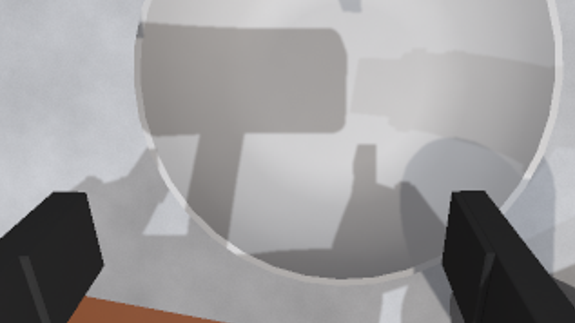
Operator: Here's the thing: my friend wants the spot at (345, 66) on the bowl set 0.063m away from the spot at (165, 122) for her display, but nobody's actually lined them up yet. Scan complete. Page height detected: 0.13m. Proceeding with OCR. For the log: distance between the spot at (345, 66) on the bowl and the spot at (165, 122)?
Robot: 0.088m
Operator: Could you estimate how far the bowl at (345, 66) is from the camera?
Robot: 0.236m
